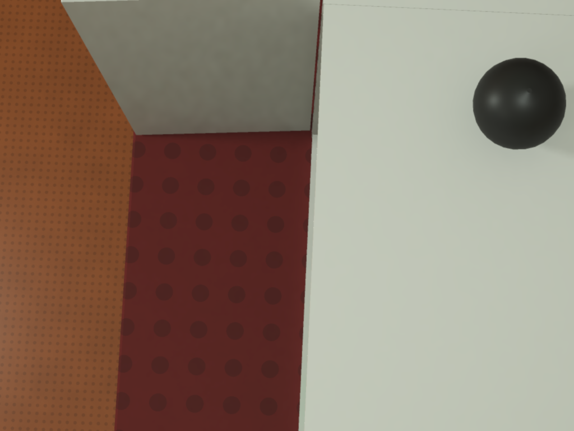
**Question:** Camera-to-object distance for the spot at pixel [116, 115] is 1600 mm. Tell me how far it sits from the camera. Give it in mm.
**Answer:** No need to estimate: it's 1600 mm.

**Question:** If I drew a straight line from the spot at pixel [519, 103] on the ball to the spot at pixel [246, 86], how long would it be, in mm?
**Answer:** I get 243 mm.

